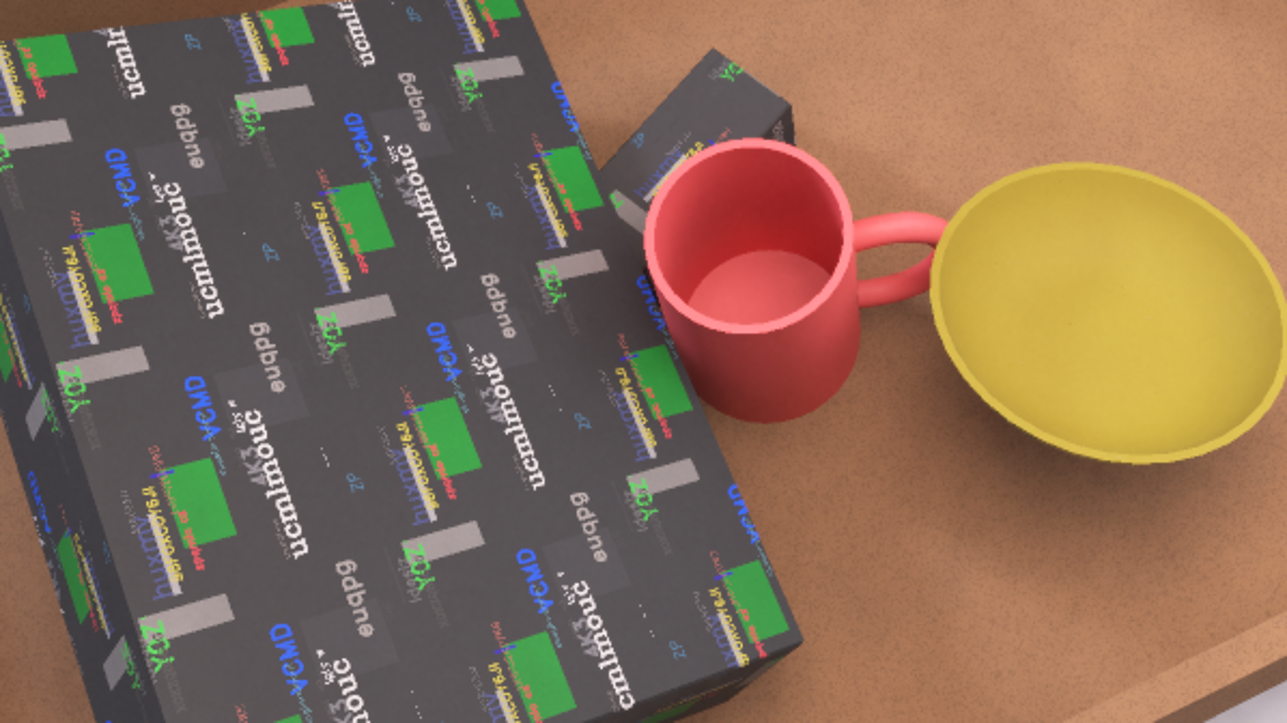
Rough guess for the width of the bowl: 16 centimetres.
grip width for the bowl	12 centimetres
